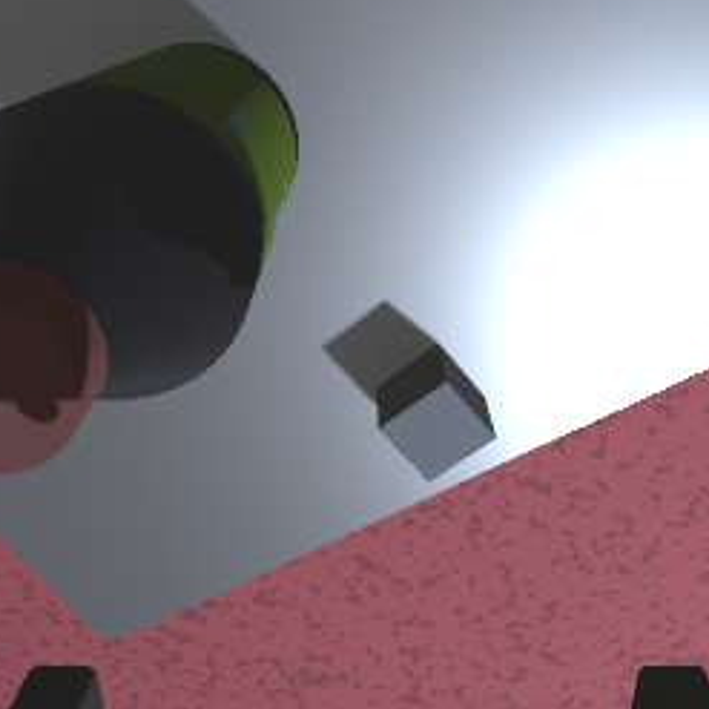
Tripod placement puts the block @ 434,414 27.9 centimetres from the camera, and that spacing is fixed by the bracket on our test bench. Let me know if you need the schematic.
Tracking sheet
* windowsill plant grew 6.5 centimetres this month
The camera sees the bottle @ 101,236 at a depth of 13 centimetres.
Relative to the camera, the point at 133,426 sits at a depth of 32.1 centimetres.
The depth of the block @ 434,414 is 27.9 centimetres.
